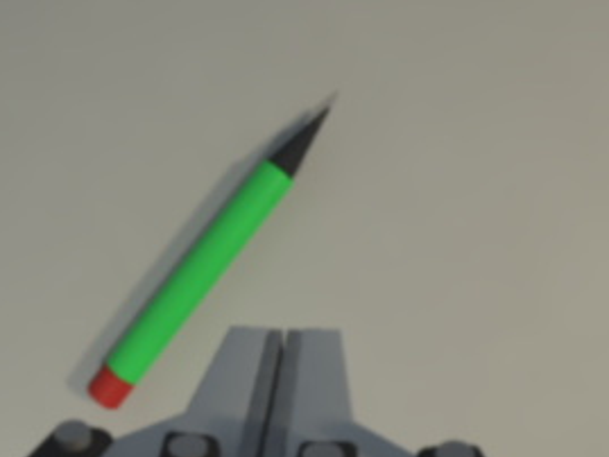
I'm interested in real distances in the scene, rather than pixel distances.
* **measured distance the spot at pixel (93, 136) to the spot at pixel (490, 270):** 17 cm
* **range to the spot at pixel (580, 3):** 24 cm
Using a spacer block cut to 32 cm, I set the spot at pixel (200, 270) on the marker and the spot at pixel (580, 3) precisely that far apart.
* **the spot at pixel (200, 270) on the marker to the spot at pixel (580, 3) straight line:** 32 cm
